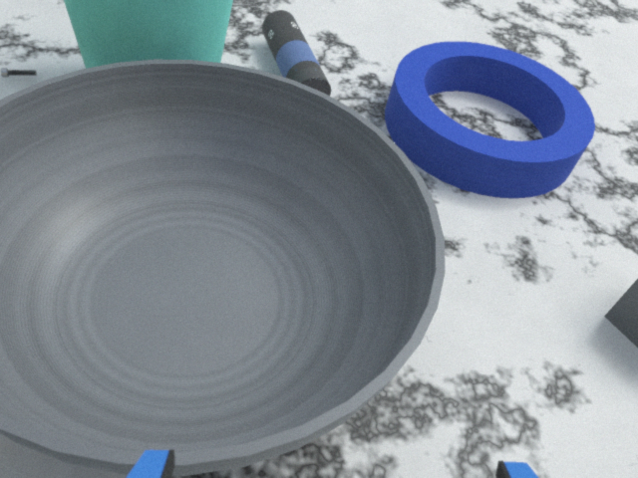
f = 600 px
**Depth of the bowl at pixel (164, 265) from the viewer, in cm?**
Roughly 23.6 cm.

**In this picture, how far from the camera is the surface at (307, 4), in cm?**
Roughly 40.6 cm.

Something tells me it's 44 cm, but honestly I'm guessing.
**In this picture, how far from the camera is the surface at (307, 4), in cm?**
Roughly 40.6 cm.

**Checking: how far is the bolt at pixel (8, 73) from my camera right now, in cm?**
Roughly 30.4 cm.

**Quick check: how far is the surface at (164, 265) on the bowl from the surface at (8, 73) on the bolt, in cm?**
Roughly 15.3 cm.

